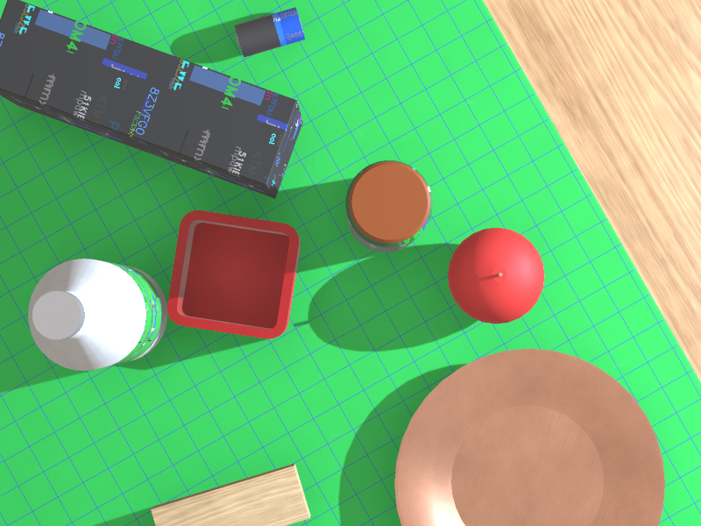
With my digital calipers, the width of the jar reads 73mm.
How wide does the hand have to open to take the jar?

73mm

